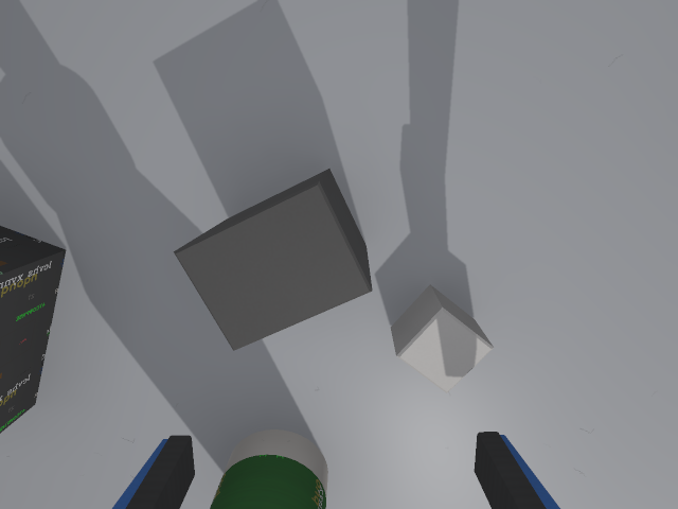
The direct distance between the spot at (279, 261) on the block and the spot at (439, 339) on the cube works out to 6.6 cm.
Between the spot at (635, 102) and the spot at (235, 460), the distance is 20.5 cm.
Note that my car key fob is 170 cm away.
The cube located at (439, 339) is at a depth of 13.7 cm.
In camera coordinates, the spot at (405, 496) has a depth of 18.7 cm.
